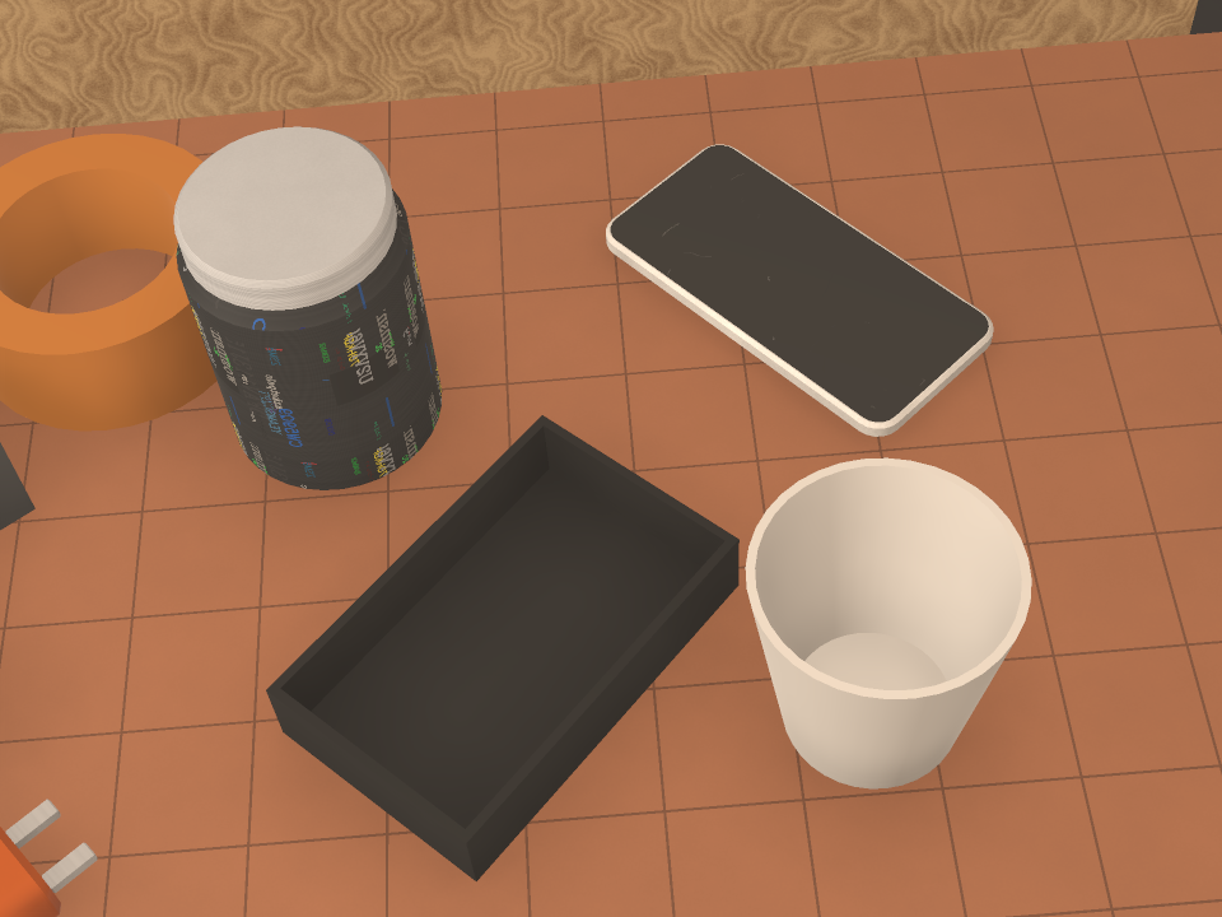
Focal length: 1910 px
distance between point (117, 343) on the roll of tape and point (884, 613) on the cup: 30 centimeters
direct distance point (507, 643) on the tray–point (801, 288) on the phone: 19 centimeters
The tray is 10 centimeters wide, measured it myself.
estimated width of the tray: 10 centimeters
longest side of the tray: 16 centimeters
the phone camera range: 80 centimeters
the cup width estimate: 9 centimeters
